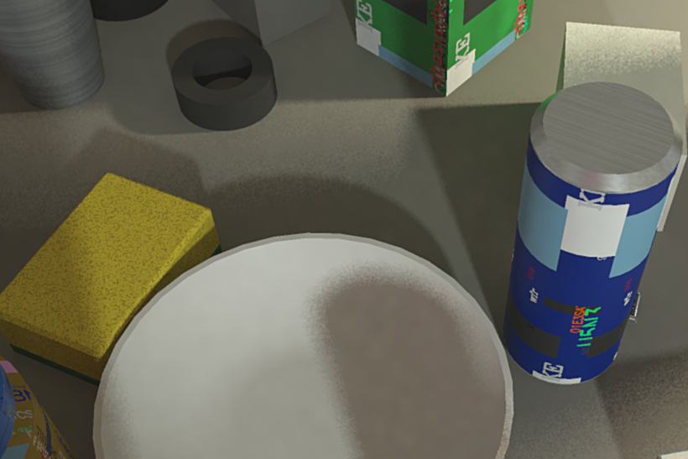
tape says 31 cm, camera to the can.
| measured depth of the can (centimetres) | 31 |
